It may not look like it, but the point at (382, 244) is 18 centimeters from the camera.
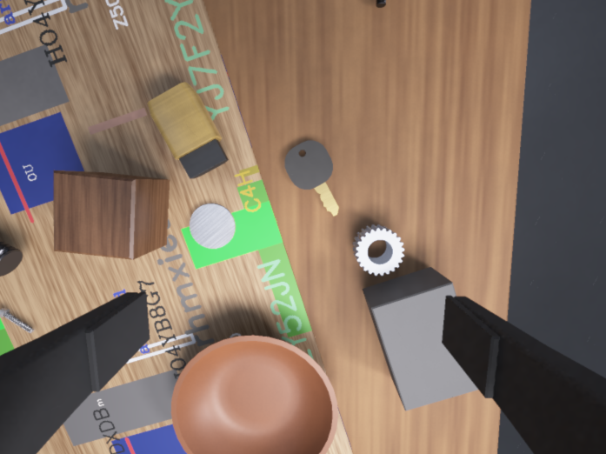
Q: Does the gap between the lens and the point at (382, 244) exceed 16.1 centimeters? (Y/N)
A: Y
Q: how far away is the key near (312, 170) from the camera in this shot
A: 17.2 centimeters
